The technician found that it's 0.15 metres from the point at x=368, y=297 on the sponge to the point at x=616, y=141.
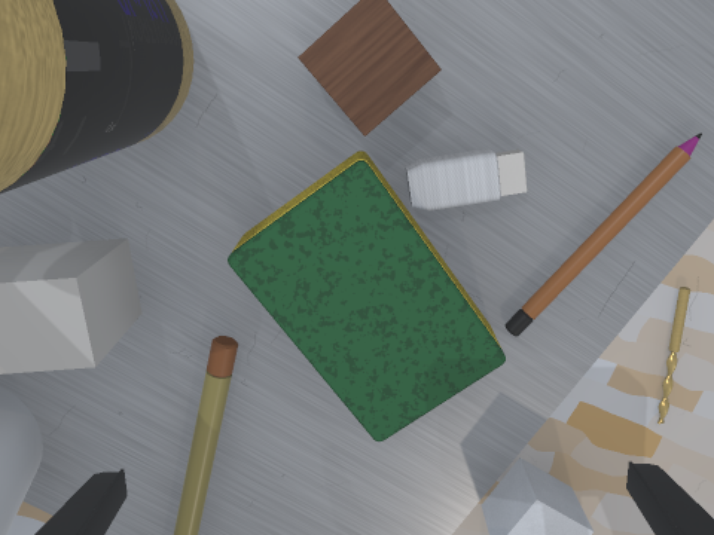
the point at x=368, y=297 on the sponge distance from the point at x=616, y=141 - 0.15 metres.
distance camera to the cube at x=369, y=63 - 0.28 metres.
